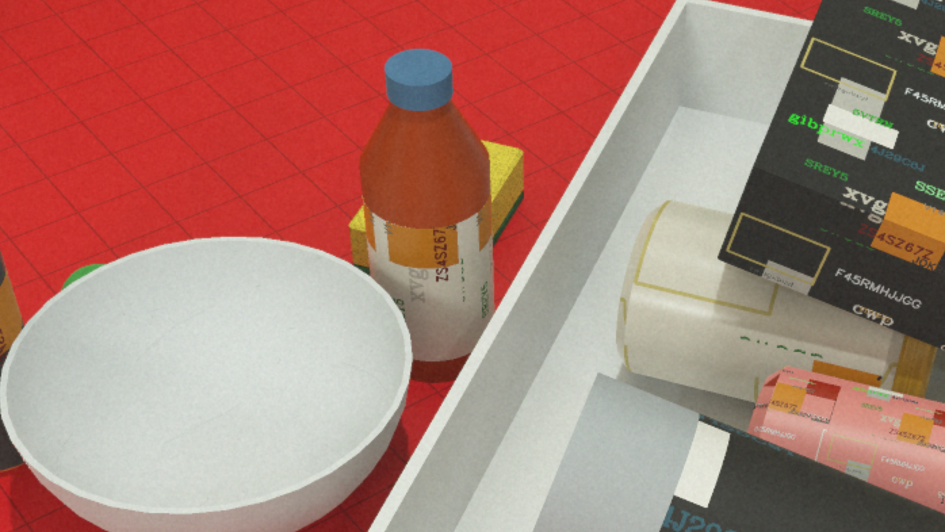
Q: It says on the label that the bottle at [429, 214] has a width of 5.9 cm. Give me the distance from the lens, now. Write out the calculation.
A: True size = 5.9 cm (as stated)
Opposite edges: (364, 218), (490, 213)
Apparent size = √((490 - 364)² + (218 - 213)²) = 126 px
Focal length ≈ 1580 px
Distance = focal length × true size / apparent size = 1580 × 5.9 / 126 = 74.0 cm
